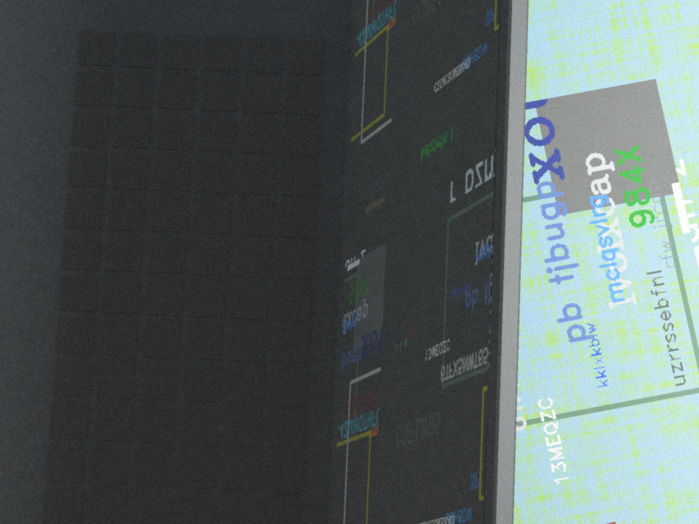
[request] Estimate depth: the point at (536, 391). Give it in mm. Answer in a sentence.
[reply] The point at (536, 391) sits 1014 millimeters from the camera.
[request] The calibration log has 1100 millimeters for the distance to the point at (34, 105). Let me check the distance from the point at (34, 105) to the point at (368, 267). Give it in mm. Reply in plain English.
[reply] Straight-line distance, the point at (34, 105) to the point at (368, 267): 190 millimeters.
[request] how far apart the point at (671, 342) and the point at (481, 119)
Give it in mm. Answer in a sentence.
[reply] The 3D distance between the point at (671, 342) and the point at (481, 119) comes to 219 millimeters.
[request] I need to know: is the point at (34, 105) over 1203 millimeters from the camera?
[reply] no
